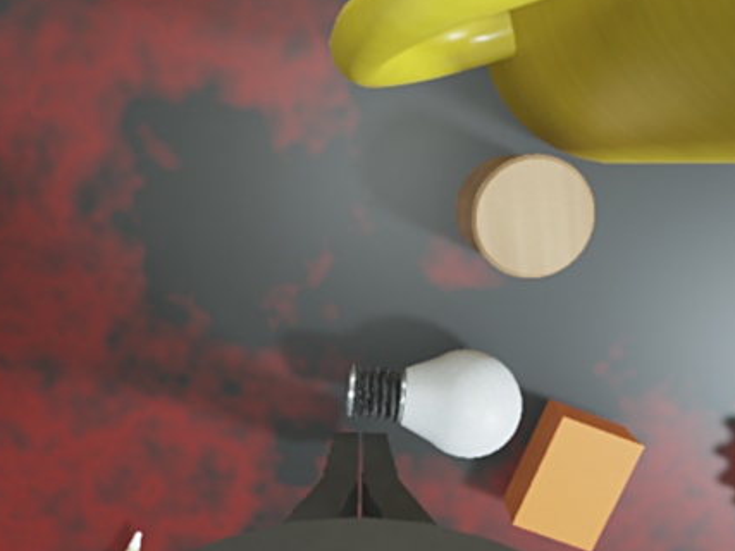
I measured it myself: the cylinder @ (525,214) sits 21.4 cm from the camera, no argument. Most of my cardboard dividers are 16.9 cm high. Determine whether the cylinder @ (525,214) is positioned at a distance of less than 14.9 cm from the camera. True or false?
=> False
